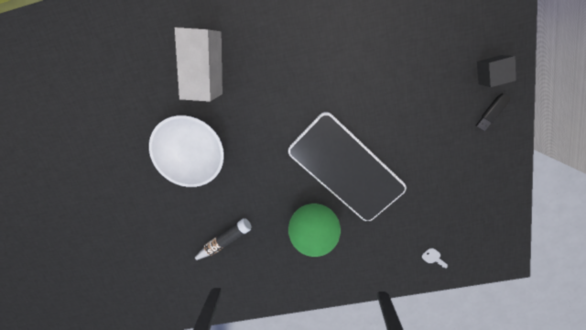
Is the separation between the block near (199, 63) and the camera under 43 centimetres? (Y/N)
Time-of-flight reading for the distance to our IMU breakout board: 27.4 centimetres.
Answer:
Y
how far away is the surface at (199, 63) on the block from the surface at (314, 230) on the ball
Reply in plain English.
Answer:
The segment joining the surface at (314, 230) on the ball and the surface at (199, 63) on the block has a length of 22.3 centimetres.
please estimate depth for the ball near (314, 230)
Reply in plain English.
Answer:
The distance between the lens and the ball near (314, 230) is 37.4 centimetres.
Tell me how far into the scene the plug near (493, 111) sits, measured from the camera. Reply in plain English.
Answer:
Seen from the camera, the plug near (493, 111) lies at a depth of 37 centimetres.
